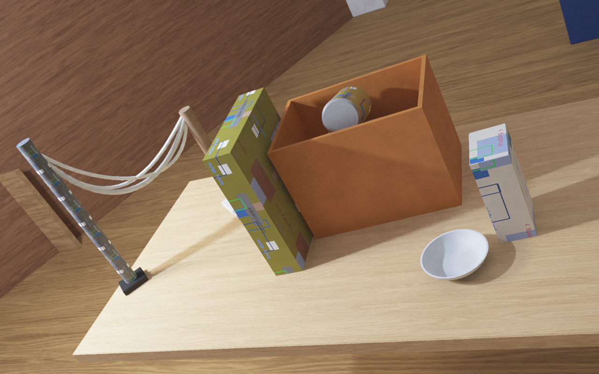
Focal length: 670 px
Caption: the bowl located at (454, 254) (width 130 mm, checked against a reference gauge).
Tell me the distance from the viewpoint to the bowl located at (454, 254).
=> In camera coordinates, the bowl located at (454, 254) has a depth of 1281 mm.
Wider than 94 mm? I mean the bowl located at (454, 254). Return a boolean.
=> true
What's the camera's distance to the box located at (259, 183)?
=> The depth of the box located at (259, 183) is 1373 mm.
